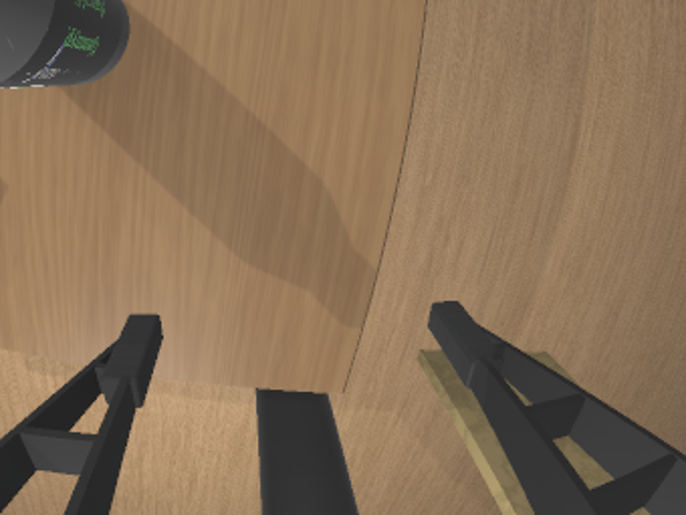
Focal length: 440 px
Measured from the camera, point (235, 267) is 21.9 centimetres away.
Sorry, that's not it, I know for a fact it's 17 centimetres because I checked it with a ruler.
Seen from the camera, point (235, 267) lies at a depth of 17 centimetres.
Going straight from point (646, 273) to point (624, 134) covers 47.4 centimetres.
